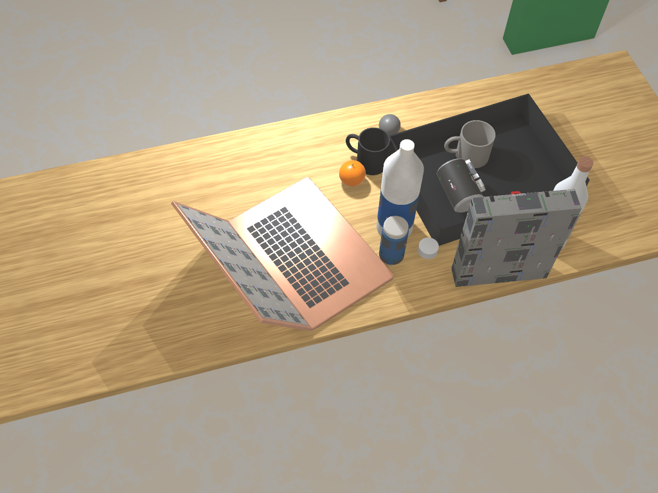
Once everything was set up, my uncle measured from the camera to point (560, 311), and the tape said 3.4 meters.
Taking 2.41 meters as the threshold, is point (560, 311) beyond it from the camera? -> yes
